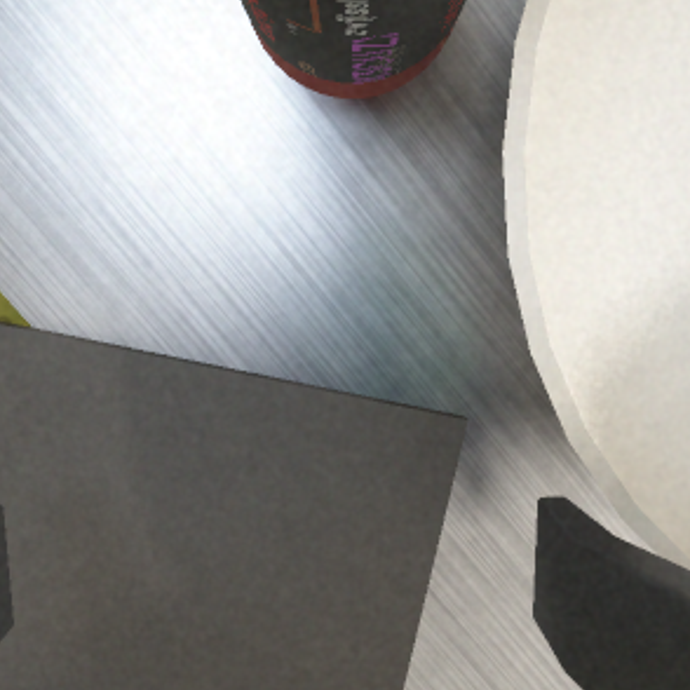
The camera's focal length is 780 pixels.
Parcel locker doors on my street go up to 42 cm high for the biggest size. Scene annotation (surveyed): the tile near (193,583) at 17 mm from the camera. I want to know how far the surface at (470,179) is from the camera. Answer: 16.3 cm
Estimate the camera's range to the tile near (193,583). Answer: It looks closer to 16.9 cm, so I'd double-check that 17 mm.
